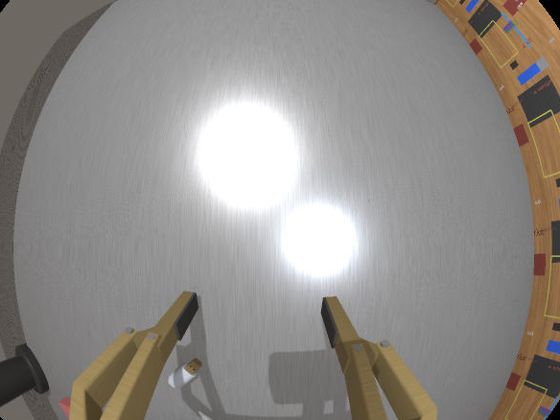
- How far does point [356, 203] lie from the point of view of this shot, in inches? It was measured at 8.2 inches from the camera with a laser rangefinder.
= 8.2
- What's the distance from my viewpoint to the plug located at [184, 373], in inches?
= 6.3
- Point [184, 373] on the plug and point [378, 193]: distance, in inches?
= 11.2
